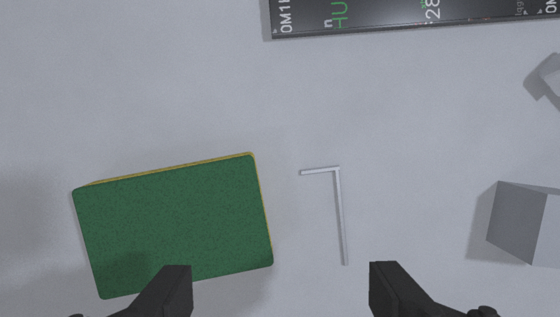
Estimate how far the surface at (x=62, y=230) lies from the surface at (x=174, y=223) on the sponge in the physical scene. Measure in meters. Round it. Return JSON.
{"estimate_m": 0.08}
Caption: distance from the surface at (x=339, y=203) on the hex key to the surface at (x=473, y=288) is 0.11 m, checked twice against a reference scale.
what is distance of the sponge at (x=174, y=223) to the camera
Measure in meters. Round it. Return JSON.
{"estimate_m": 0.2}
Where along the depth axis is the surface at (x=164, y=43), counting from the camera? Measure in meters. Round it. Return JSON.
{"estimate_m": 0.21}
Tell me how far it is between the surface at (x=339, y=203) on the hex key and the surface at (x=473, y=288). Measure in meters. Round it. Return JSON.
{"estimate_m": 0.11}
